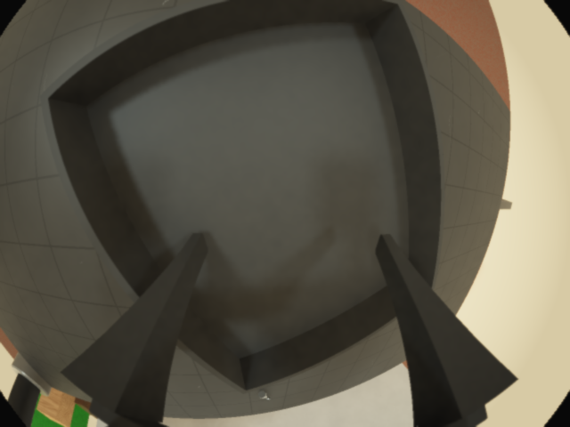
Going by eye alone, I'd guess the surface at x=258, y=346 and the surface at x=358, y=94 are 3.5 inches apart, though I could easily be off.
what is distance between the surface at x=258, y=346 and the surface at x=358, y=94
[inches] About 7.6 inches.
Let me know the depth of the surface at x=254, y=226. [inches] About 4.4 inches.
